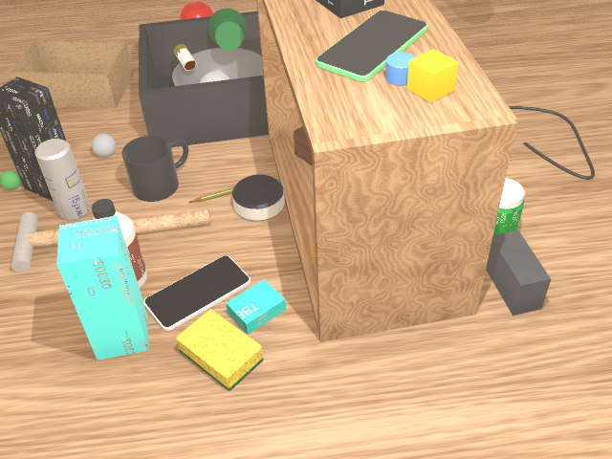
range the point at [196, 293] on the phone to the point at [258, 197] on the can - 0.199 m
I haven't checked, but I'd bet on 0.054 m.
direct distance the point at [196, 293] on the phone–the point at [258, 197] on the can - 0.199 m
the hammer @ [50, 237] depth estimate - 1.085 m
